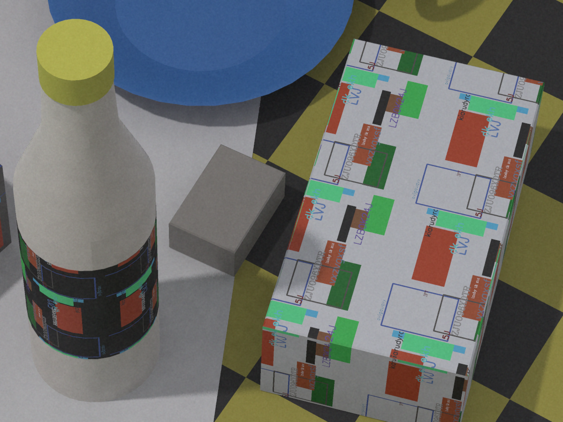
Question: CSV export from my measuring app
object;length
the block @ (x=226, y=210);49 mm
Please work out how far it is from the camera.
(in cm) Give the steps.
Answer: Actual span = 4.9 cm (given)
Edge pixels: (195, 259), (257, 160)
Span in pixels = √((257 − 195)² + (259 − 160)²) = 117 px
Focal length ≈ 2490 px
Depth = focal length × actual span ÷ span in pixels = 2490 × 4.9 ÷ 117 = 104.3 cm
